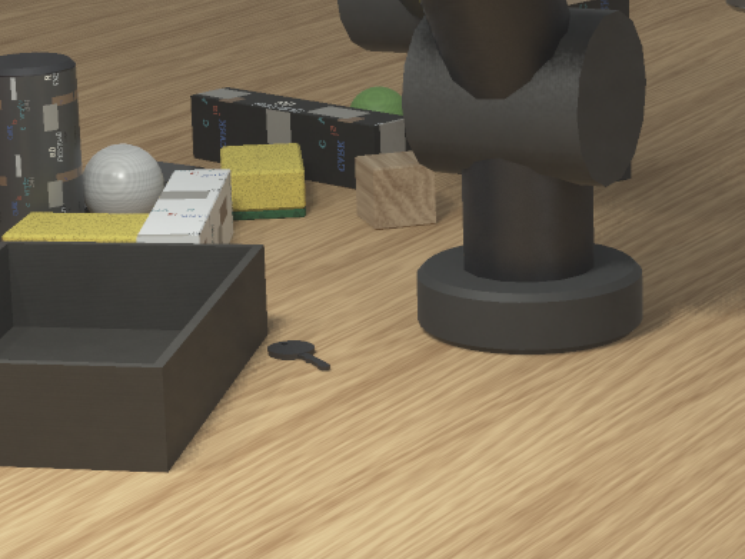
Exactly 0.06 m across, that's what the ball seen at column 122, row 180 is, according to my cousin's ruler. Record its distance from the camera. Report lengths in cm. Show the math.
Physical size = 6.0 cm (your figure)
Opposite edges: (83, 179), (163, 179)
Size in the image = 163 - 83 = 80 px
Focal length ~ 2490 px
Depth = focal length * physical size / size in the image = 2490 * 6.0 / 80 = 186.8 cm
